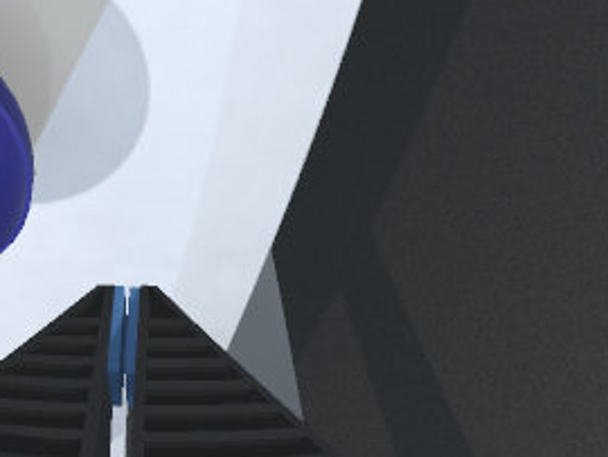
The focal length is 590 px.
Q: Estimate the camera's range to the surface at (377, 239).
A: Around 70.4 cm
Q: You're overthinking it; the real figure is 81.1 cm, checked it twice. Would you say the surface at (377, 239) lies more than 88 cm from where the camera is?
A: No
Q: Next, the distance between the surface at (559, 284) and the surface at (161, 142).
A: Around 34.8 cm
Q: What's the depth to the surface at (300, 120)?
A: Around 41.5 cm
